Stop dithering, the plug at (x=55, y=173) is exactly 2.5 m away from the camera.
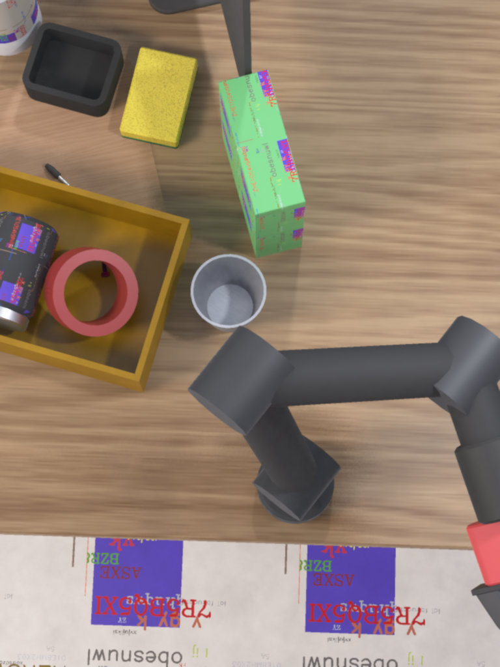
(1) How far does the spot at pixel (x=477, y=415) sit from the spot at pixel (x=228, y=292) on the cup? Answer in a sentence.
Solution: I get 0.63 m.
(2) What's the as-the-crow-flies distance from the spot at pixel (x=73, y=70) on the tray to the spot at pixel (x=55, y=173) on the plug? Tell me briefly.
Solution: 0.17 m
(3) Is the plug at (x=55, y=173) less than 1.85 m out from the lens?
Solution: No
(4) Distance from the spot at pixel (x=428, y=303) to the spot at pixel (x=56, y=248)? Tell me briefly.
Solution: Straight line: 0.56 m.
